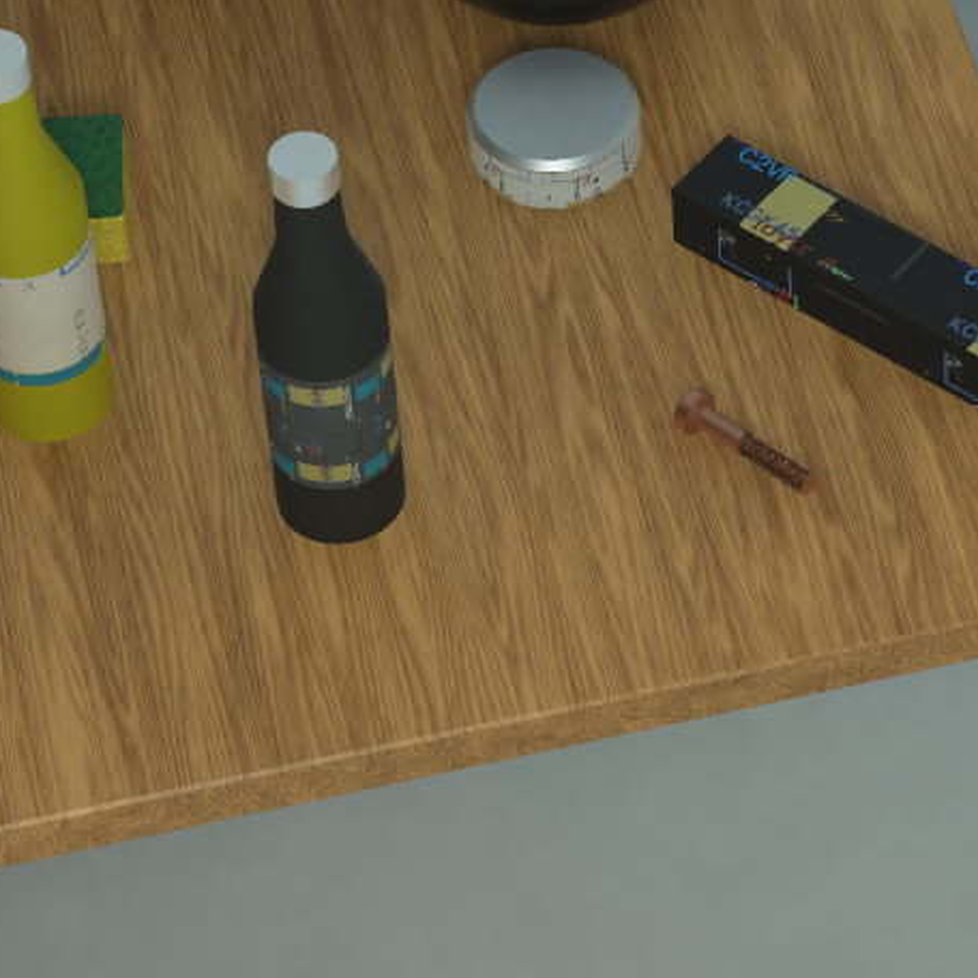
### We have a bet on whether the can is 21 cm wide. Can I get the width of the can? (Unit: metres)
0.08 m.

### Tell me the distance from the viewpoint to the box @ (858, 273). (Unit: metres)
2.51 m.

